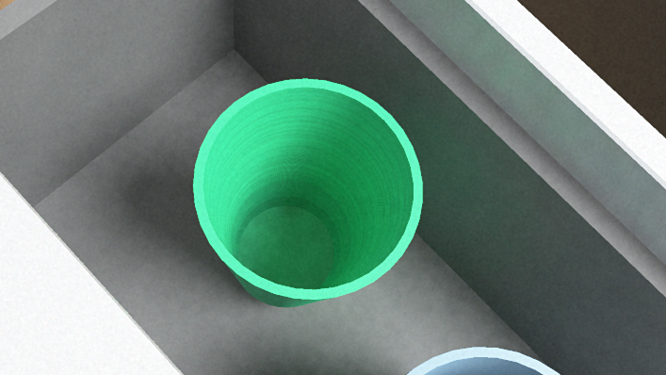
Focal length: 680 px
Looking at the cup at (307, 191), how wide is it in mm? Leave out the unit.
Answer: 72
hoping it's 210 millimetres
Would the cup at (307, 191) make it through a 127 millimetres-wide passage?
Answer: yes
